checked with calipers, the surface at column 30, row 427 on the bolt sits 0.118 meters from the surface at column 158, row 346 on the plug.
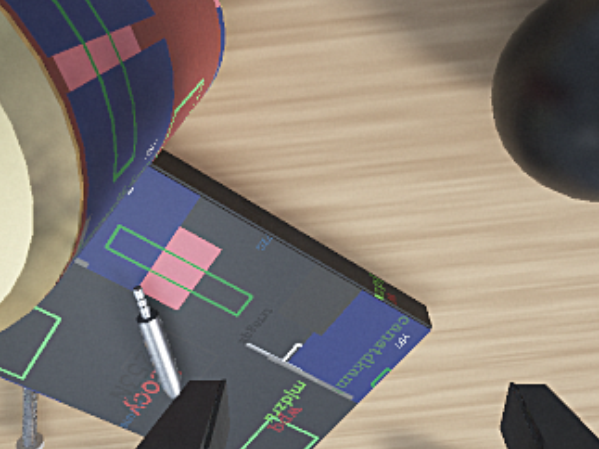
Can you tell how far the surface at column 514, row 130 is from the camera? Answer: 0.168 meters
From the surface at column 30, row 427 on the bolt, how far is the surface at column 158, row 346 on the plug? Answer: 0.118 meters
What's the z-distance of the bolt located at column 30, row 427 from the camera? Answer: 0.312 meters
